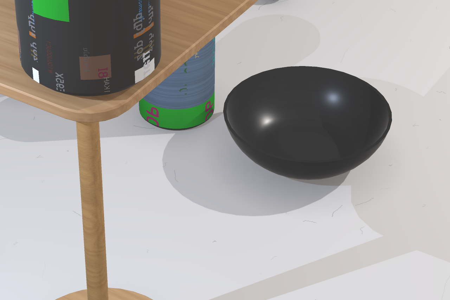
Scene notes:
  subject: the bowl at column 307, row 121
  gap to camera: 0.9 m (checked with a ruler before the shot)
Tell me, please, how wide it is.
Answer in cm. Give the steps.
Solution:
Depth = 90.0 cm (your figure)
Endpoints: (225, 122), (391, 122)
Span in pixels = 391 − 225 = 166 px
Focal length ≈ 1320 px
True span = depth × span in pixels ÷ focal length = 90.0 × 166 ÷ 1320 = 11.3 cm
